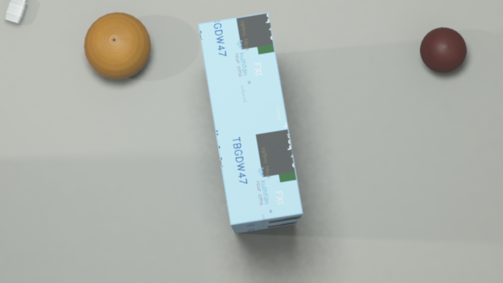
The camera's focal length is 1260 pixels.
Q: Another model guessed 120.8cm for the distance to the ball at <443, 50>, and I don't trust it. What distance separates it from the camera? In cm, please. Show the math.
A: Real size ≈ 4.2 cm
Edges: (420, 50), (466, 50)
Apparent size = 466 − 420 = 46 px
Depth = focal length × real size ÷ apparent size = 1260 × 4.2 ÷ 46 = 115.0 cm
